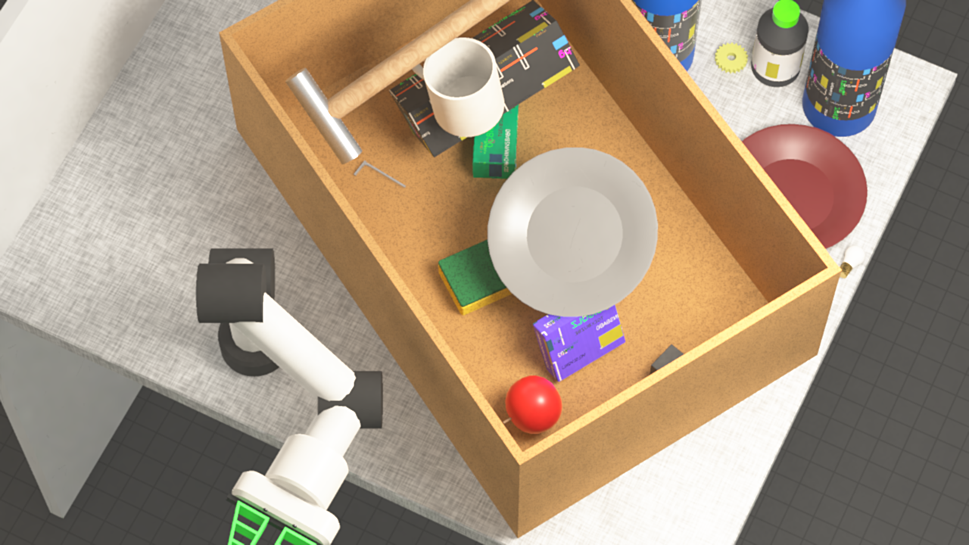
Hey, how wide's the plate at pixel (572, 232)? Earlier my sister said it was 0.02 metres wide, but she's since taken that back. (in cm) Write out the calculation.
Distance from the camera ≈ 283.4 cm
Edge pixels: (488, 232), (657, 232)
Span in pixels = 657 − 488 = 169 px
Focal length ≈ 2580 px
Physical span = distance from the camera × span in pixels / focal length = 283.4 × 169 / 2580 = 18.6 cm
